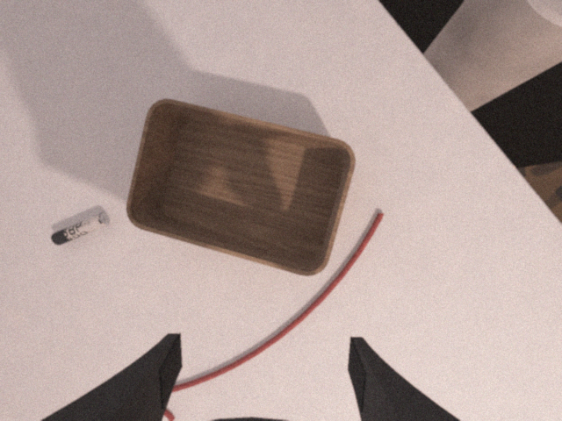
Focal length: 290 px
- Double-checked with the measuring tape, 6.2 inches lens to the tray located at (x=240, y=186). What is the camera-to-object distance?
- 6.2 inches.
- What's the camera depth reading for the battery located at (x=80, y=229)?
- Around 6.4 inches.
